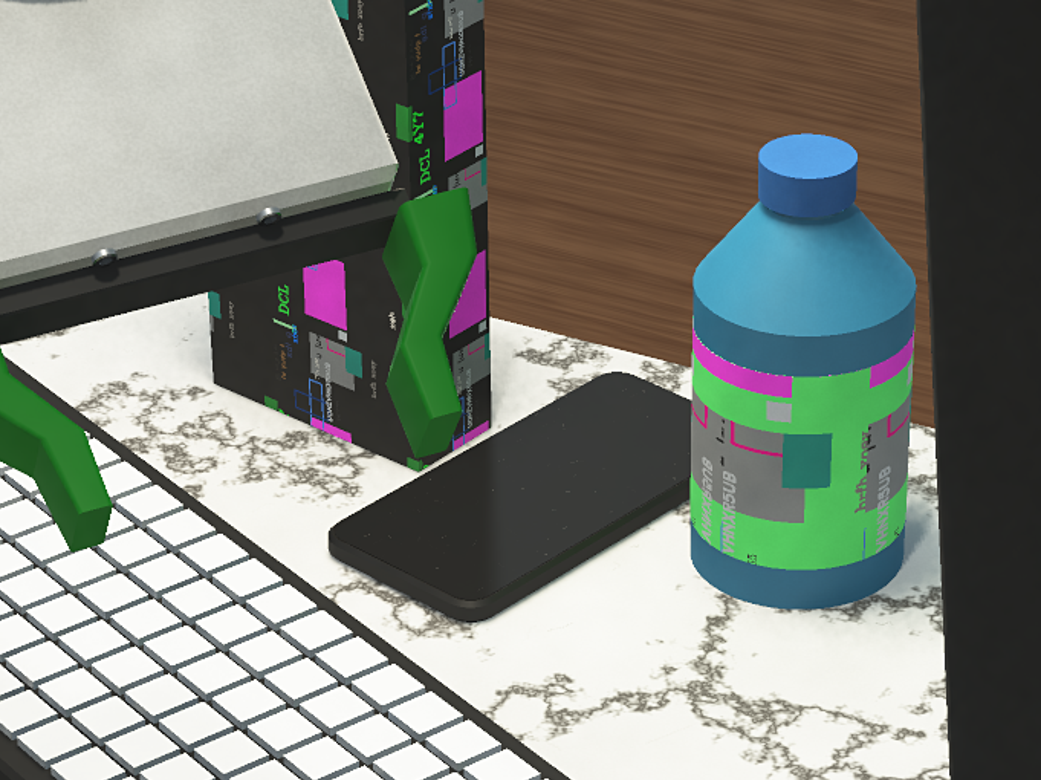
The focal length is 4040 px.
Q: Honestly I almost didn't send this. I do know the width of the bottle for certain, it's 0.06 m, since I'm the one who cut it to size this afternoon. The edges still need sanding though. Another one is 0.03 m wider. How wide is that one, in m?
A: It works out to 0.09 m.
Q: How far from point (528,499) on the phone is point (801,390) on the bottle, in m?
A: I get 0.11 m.
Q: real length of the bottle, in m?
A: 0.13 m end to end.
